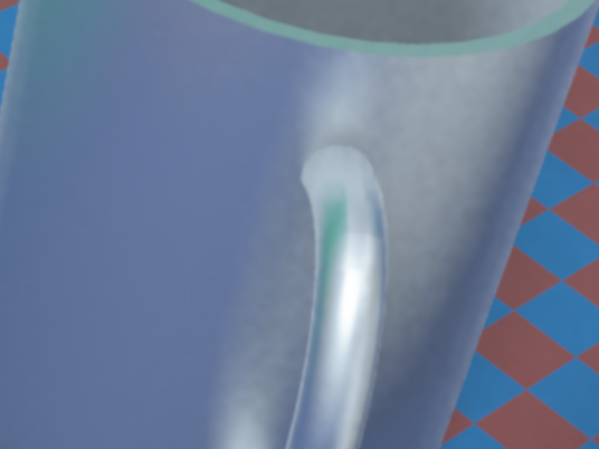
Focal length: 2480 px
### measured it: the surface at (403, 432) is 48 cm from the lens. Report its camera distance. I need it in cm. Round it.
48

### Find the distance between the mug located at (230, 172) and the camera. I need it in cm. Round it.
42

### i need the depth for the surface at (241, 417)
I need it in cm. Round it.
46

